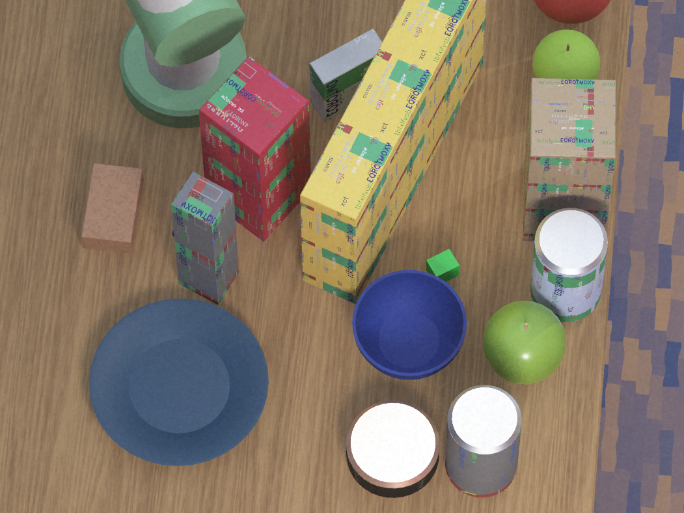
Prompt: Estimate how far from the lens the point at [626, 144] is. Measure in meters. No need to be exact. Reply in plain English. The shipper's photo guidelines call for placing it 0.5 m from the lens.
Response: Seen from the camera, the point at [626, 144] lies at a depth of 4.8 m.

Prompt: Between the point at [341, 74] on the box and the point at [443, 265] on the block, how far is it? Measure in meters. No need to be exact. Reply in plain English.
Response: Taking depth into account, the point at [443, 265] on the block and the point at [341, 74] on the box are 0.2 m apart.

